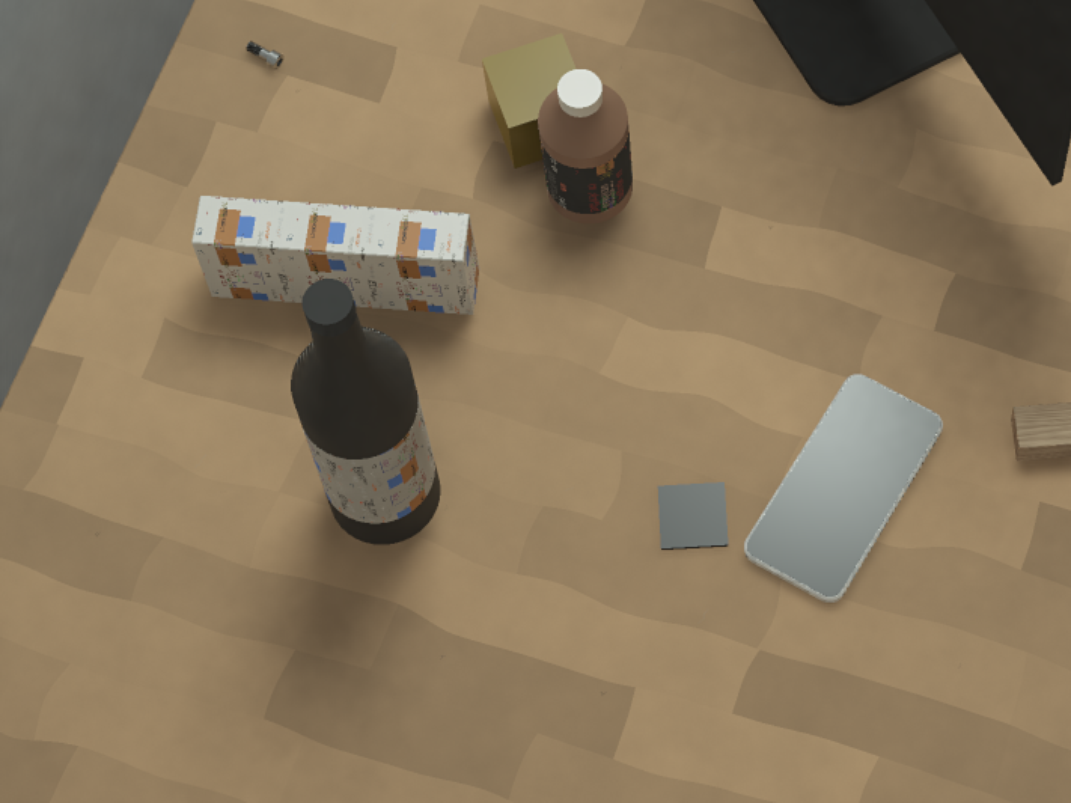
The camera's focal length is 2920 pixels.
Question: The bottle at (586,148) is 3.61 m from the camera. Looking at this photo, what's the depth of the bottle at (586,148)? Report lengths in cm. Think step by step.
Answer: Depth = 361.0 cm, as given
So the depth is 361.0 cm.
